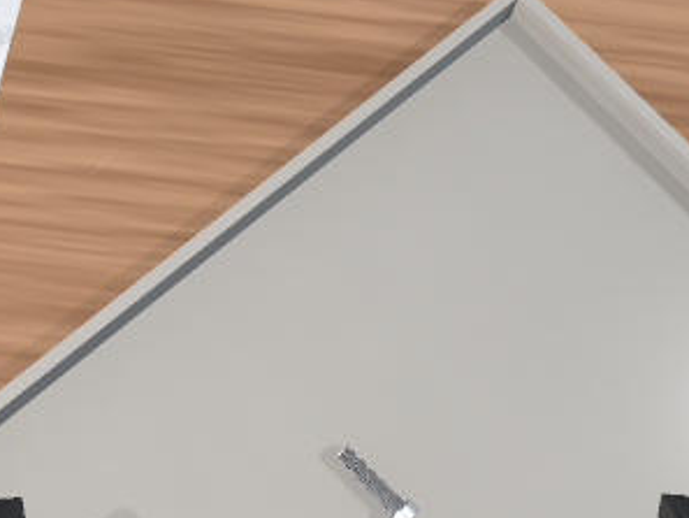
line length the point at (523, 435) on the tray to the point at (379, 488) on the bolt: 4.2 cm
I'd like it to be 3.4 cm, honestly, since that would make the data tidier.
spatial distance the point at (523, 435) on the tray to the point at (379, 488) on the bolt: 4.2 cm
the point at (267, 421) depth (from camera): 21.2 cm
